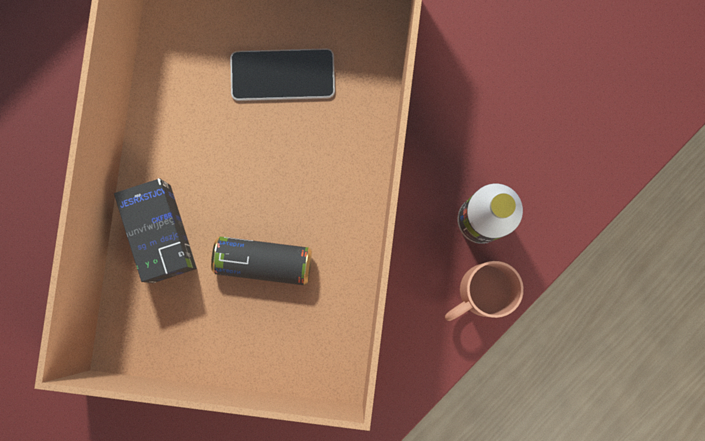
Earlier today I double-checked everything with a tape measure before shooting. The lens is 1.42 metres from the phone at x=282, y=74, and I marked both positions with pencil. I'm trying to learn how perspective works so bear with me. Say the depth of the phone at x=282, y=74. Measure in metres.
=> 1.42 metres from the camera.
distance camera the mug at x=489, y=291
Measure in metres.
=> 1.4 metres.
